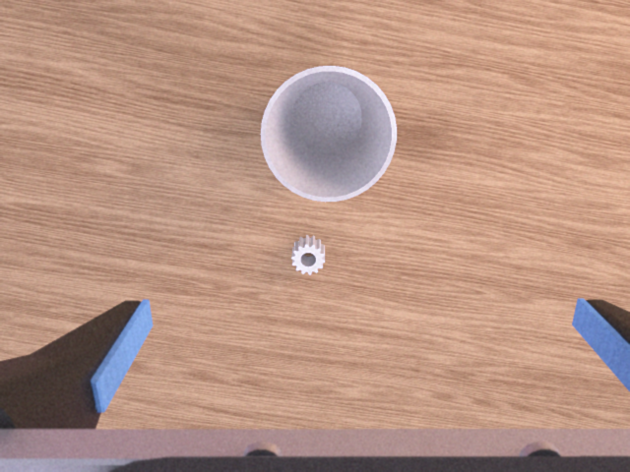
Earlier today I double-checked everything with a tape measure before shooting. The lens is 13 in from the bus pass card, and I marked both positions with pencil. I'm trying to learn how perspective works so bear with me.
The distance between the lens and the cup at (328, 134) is 15.1 in.
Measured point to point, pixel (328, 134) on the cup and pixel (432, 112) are 3.1 in apart.
